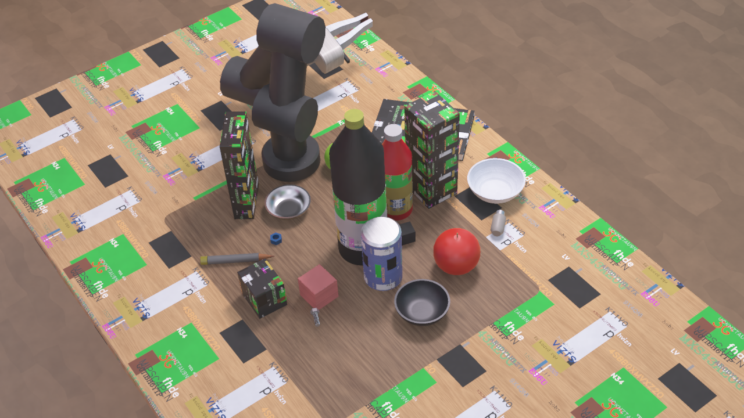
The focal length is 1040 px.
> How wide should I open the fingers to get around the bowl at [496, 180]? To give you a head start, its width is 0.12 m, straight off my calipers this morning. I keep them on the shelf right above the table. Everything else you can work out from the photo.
0.12 m
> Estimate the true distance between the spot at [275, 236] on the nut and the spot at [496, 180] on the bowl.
0.49 m
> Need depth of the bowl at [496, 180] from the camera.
2.23 m
